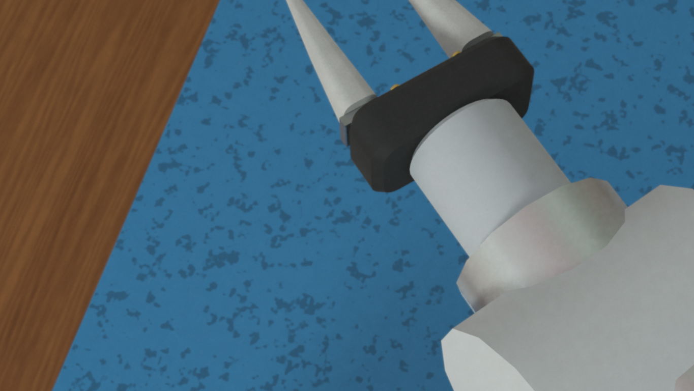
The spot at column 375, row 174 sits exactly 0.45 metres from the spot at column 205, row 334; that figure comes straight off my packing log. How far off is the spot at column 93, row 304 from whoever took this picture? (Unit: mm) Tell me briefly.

The depth is 1407 millimeters.

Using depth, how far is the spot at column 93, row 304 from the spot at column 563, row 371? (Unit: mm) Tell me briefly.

It comes to 657 millimeters.

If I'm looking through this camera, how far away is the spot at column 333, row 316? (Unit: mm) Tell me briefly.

Depth: 1403 millimeters.

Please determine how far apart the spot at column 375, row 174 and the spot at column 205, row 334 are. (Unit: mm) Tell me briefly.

It comes to 450 millimeters.

